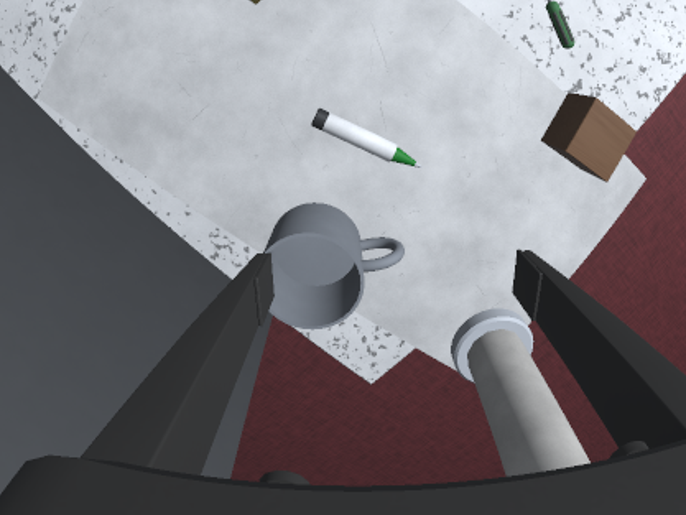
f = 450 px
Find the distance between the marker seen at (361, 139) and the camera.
Approx. 14.6 inches
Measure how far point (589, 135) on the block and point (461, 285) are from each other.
Approx. 7.6 inches
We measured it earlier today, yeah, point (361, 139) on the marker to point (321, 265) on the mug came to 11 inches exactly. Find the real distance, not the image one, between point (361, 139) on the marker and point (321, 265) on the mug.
11 inches
